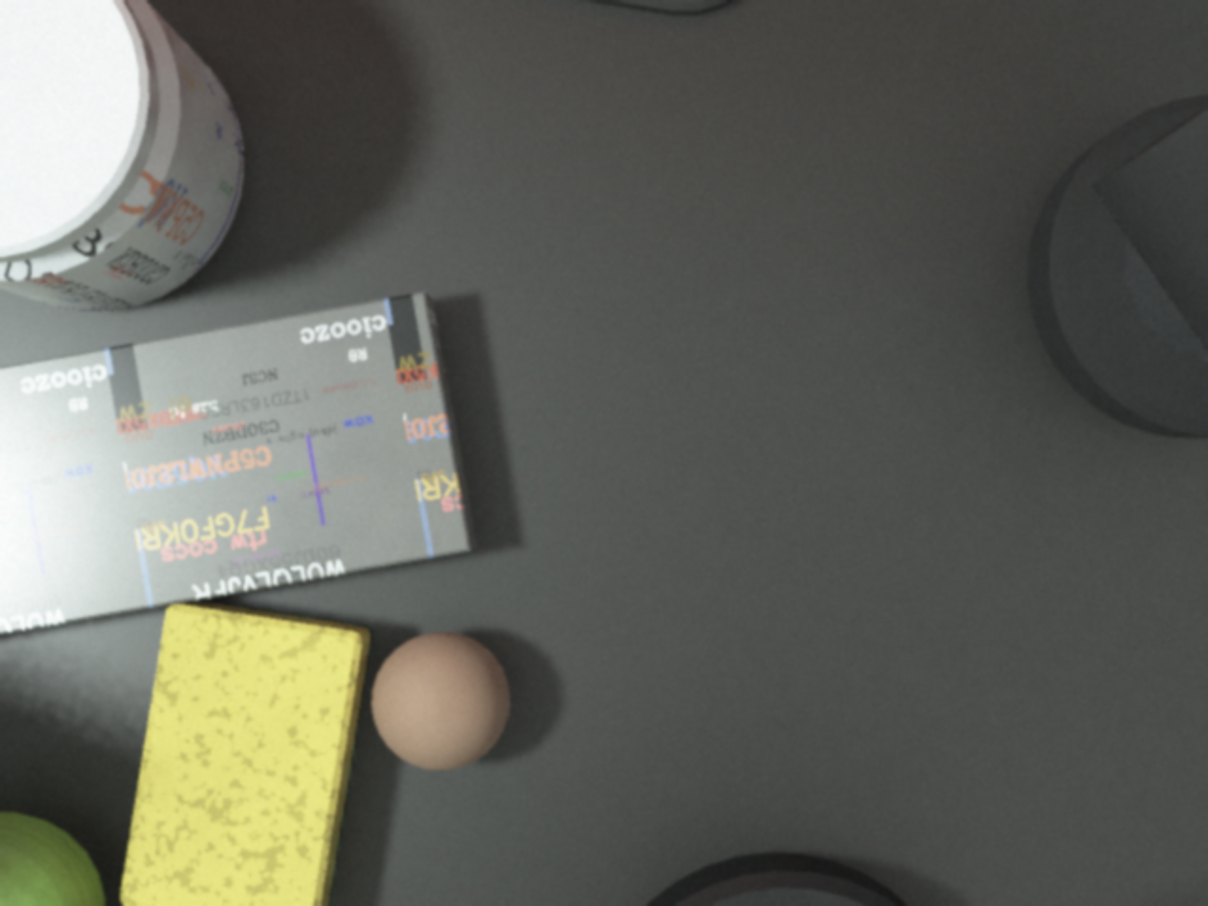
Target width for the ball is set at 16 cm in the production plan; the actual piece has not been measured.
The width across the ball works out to 3.9 cm.
